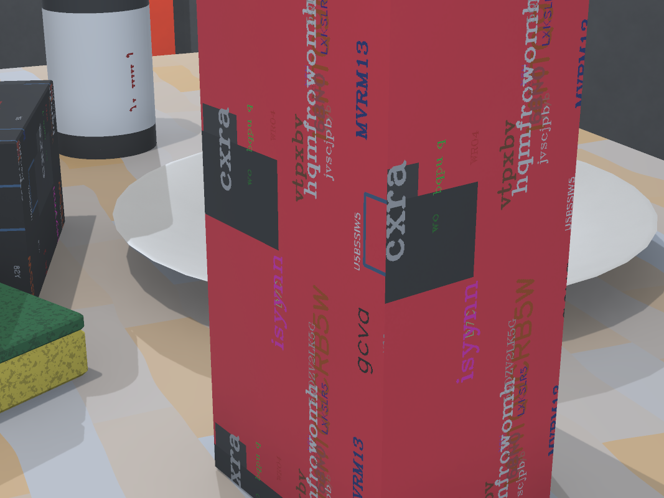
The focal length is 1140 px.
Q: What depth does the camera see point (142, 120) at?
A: Around 0.733 m
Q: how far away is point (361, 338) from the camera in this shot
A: Around 0.294 m
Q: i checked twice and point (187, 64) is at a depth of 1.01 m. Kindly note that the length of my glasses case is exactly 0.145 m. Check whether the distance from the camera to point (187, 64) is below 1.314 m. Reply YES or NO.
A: YES
